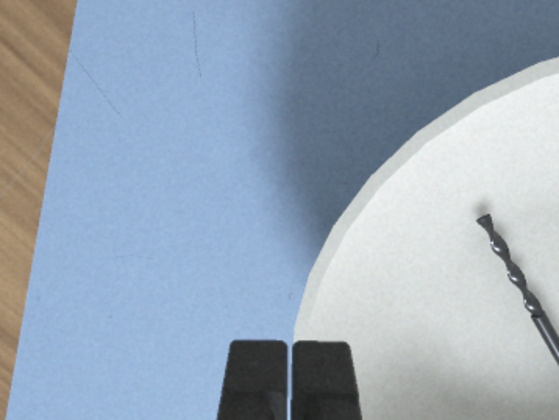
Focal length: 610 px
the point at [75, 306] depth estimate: 18.4 centimetres
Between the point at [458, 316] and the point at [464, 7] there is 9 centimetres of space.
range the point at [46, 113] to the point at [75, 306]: 6.3 centimetres
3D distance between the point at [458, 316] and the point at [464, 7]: 9 centimetres
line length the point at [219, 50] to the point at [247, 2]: 1.5 centimetres
